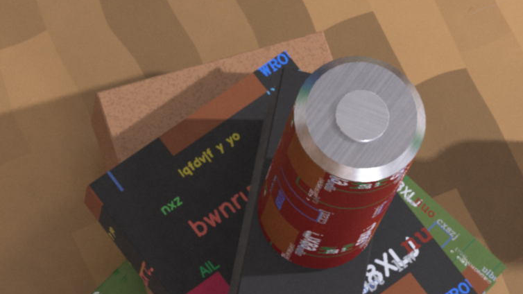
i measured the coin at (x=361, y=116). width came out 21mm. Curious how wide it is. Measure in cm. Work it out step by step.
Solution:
Real size ≈ 2.1 cm (as stated)
So the width is 2.1 cm.
